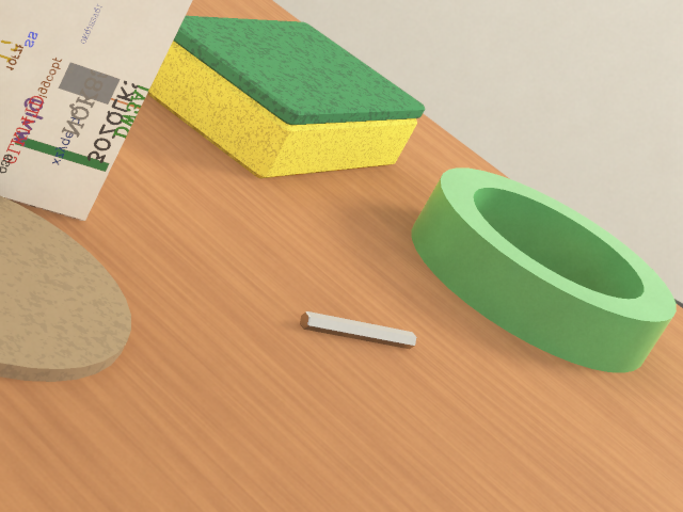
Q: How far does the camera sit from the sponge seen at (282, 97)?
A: 60.3 centimeters
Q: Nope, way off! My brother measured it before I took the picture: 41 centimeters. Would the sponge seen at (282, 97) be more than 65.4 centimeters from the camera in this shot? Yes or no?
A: no
